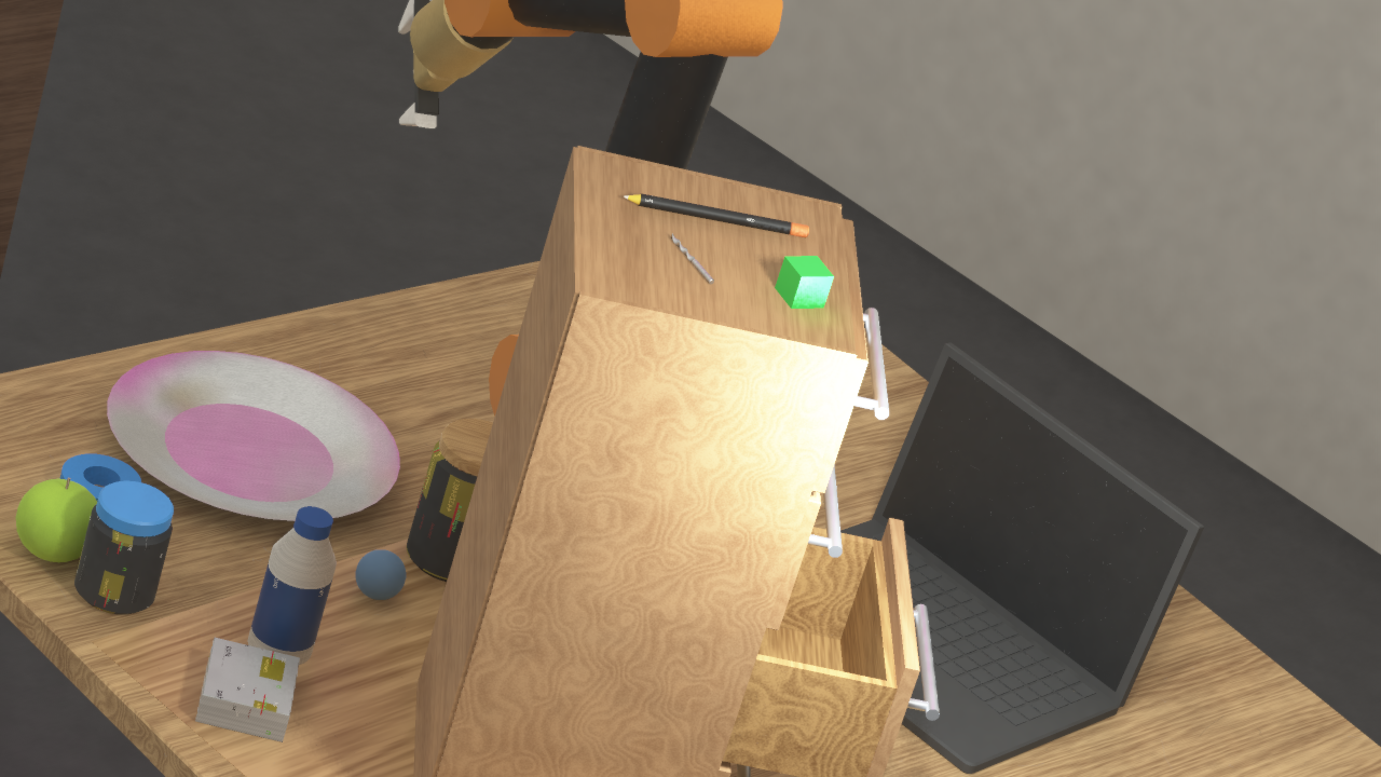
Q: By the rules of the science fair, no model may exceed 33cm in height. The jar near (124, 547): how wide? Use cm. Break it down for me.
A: Depth ≈ 411.1 cm
Opposite edges: (86, 538), (164, 557)
Size in pixels = sqrt((164 - 86)^2 + (557 - 538)^2) = 80 px
Focal length ≈ 5030 px
True size = depth * size in pixels / focal length = 411.1 * 80 / 5030 = 6.5 cm
